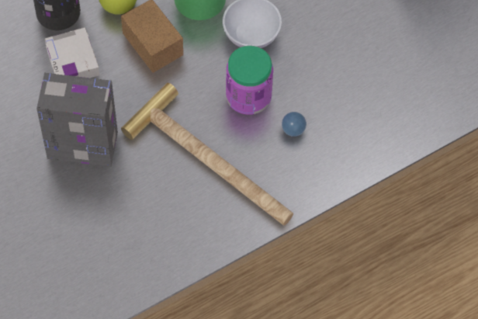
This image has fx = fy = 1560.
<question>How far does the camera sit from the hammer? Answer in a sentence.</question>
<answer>It's roughly 2.48 metres from the lens.</answer>
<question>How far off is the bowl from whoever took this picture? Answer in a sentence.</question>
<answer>It's 2.62 metres away.</answer>
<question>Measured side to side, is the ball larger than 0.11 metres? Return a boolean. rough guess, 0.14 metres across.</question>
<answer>False</answer>
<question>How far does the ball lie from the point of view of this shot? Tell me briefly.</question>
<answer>2.49 metres, roughly.</answer>
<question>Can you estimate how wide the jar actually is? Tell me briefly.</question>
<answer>Close to 0.07 metres.</answer>
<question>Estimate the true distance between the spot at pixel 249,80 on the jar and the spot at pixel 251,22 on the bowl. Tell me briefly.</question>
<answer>Estimated: 0.2 metres.</answer>
